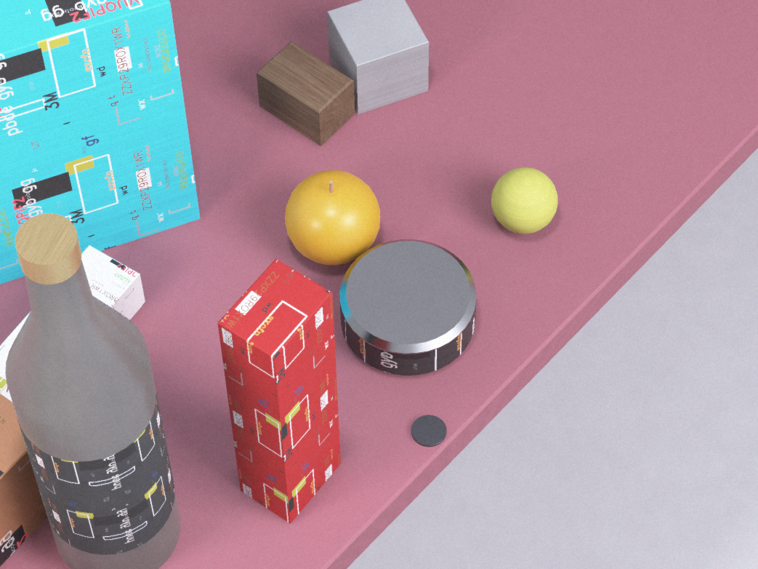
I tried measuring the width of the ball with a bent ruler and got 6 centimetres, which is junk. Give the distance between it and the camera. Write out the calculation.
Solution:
True span ≈ 4.2 cm
Edge pixels: (491, 200), (557, 200)
Span in pixels = 557 − 491 = 66 px
Focal length ≈ 2060 px
Distance from the camera = focal length × true span / span in pixels = 2060 × 4.2 / 66 = 131.1 cm
